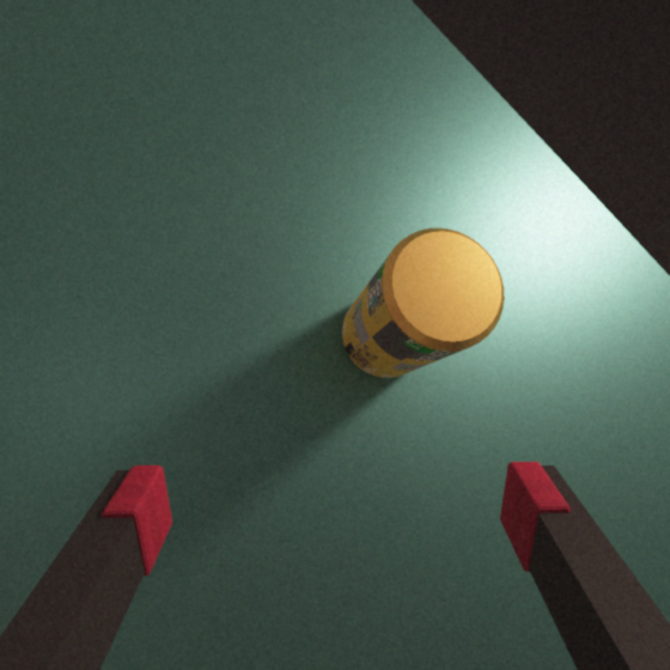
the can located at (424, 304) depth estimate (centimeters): 23
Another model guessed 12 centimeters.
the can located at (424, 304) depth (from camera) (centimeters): 23
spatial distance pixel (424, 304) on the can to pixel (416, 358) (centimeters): 4
